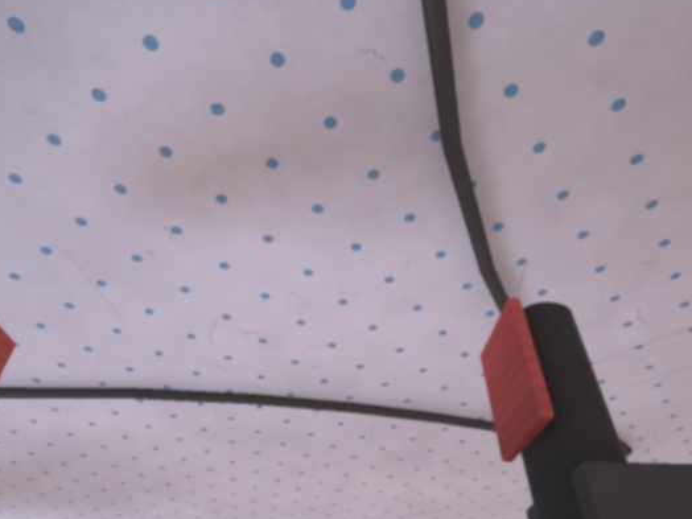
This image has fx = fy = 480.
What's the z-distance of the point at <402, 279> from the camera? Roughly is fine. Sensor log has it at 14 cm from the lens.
It's 14 cm away.
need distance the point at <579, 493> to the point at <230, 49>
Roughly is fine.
It comes to 10 cm.
